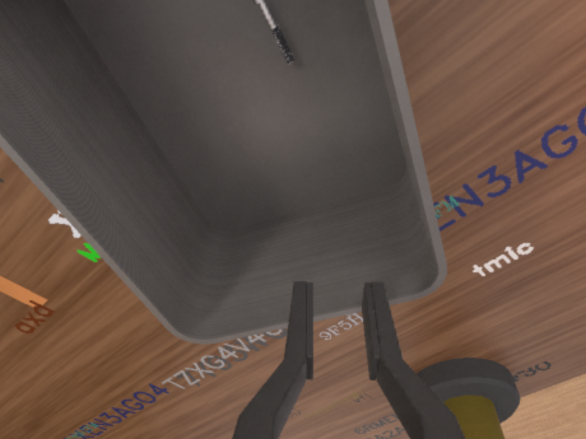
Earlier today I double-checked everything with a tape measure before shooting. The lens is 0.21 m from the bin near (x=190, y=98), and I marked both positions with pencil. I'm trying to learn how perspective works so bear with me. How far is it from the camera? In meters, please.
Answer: 0.21 m
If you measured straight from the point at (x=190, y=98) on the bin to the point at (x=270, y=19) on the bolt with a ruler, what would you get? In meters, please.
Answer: about 0.055 m
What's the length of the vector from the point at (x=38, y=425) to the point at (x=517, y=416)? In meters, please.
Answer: about 2.295 m
